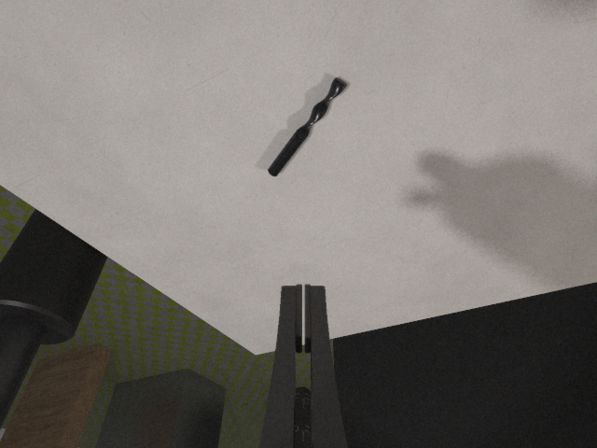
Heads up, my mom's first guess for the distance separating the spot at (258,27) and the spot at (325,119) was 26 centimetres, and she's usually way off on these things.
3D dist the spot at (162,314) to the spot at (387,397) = 161.2 centimetres.
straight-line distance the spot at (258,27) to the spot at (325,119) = 6 centimetres.
